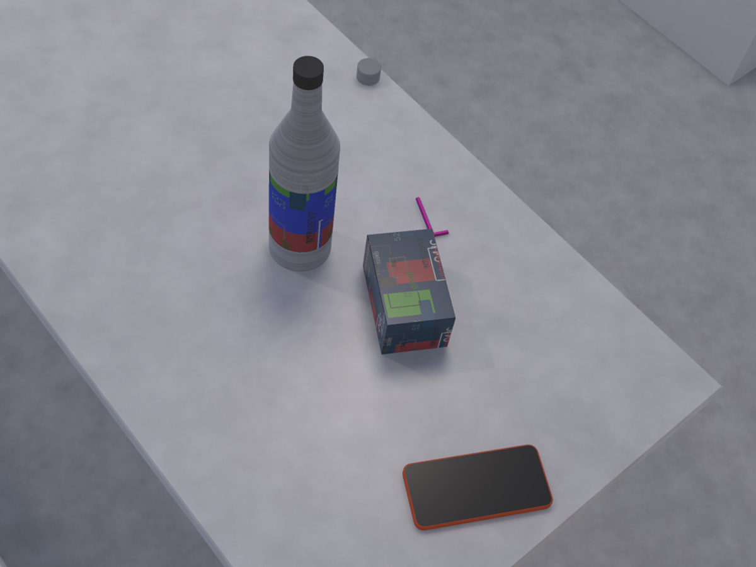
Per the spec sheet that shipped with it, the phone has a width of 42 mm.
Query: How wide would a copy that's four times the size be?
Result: 168 mm.
